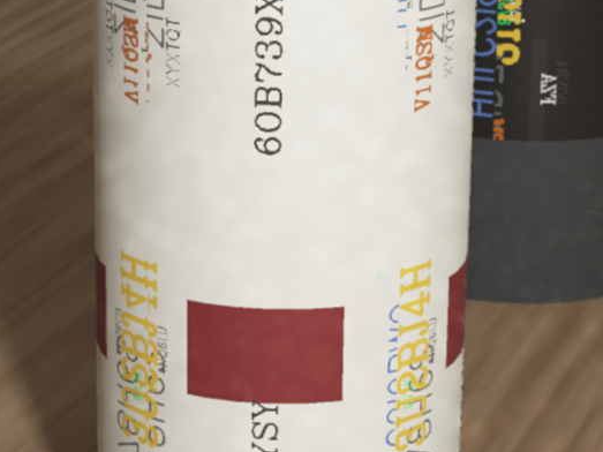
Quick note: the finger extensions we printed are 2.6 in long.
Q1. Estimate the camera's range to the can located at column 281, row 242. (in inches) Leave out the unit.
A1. 17.4

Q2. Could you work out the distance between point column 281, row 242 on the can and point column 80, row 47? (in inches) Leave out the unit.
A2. 16.6

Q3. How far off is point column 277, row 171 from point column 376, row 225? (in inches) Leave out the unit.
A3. 0.8

